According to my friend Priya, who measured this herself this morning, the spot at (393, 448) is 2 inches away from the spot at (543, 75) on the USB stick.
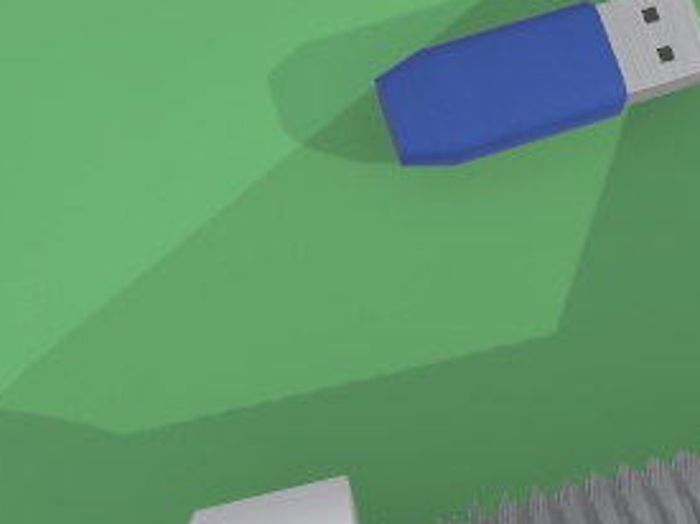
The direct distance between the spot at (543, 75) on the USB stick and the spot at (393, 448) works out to 2 inches.
